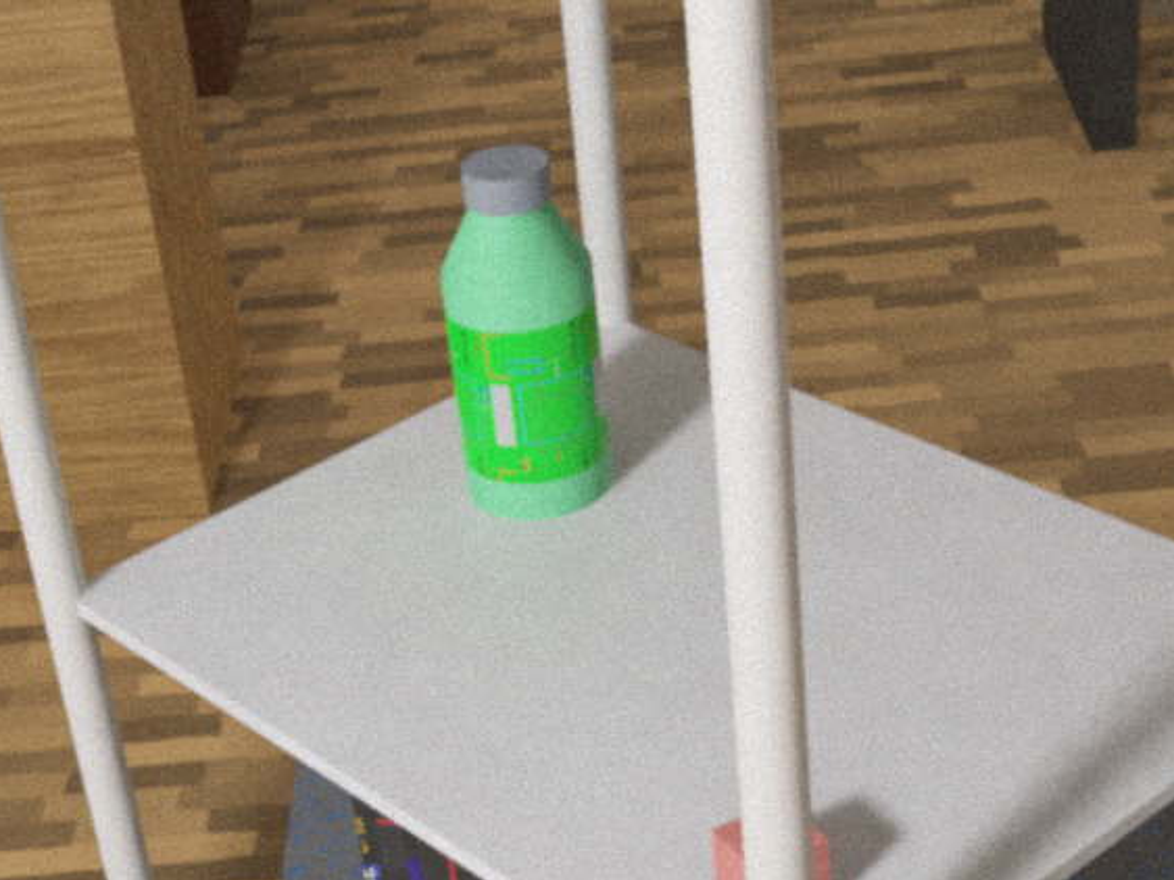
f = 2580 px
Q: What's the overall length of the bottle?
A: 13.2 cm
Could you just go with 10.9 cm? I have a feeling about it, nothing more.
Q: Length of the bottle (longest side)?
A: 13.2 cm
